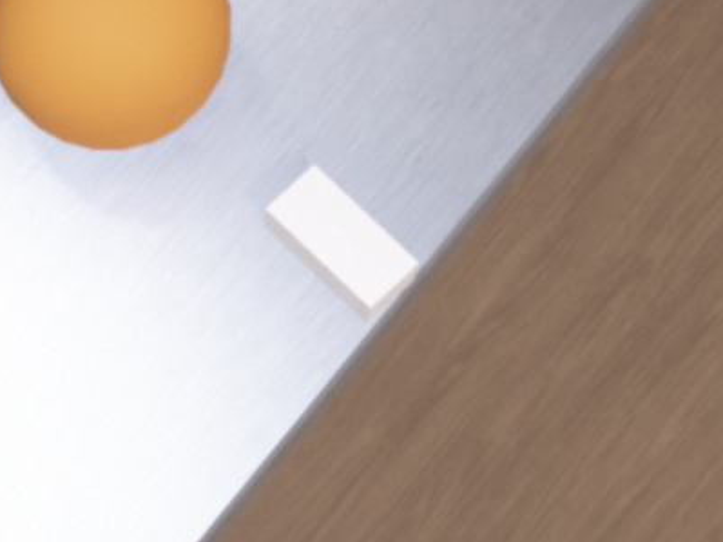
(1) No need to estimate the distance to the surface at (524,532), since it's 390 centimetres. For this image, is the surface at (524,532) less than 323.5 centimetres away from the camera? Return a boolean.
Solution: false
